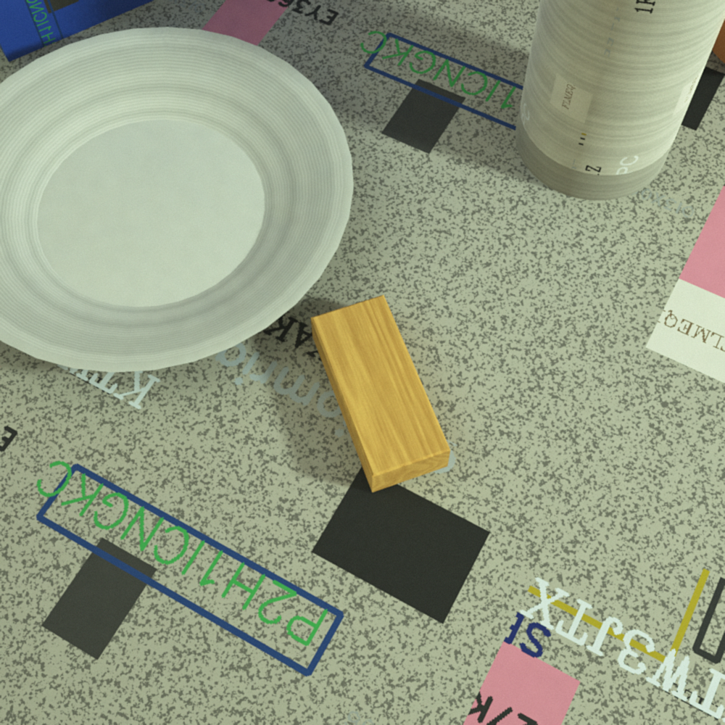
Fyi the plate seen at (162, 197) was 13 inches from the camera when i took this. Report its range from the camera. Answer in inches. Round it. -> 13 inches
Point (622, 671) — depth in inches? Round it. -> 10 inches
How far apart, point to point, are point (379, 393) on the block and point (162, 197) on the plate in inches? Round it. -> 4 inches
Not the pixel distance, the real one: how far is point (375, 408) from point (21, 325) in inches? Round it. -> 4 inches
